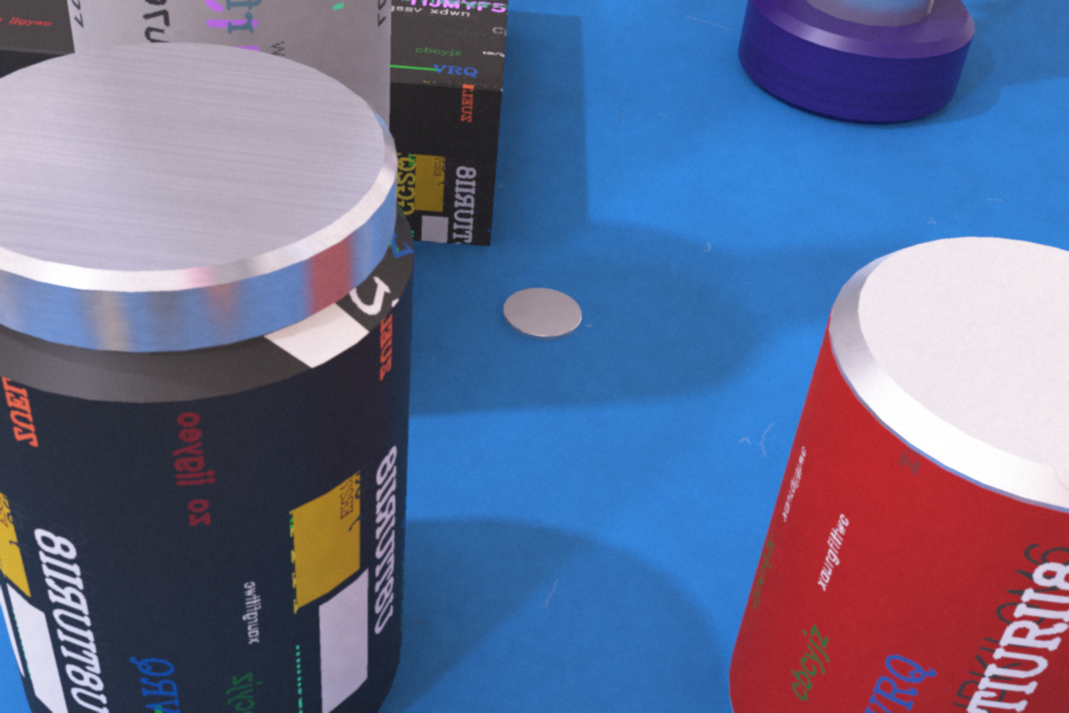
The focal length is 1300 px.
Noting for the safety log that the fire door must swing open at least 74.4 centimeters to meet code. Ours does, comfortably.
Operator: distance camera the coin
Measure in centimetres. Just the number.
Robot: 40
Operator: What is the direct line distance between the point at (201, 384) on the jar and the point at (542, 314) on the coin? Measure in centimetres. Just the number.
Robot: 21.3
